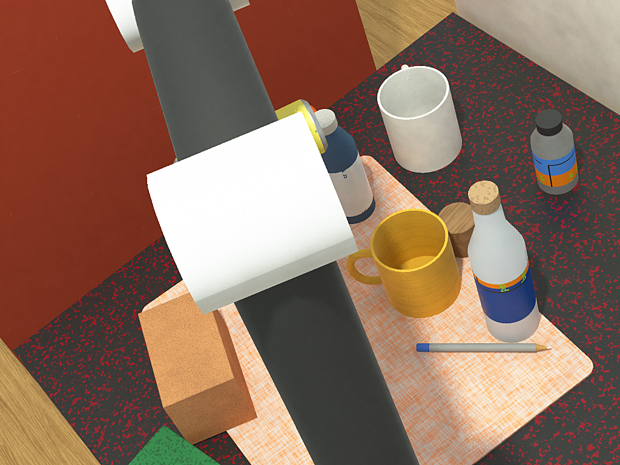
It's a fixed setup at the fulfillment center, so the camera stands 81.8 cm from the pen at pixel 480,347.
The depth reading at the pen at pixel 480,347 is 81.8 cm.
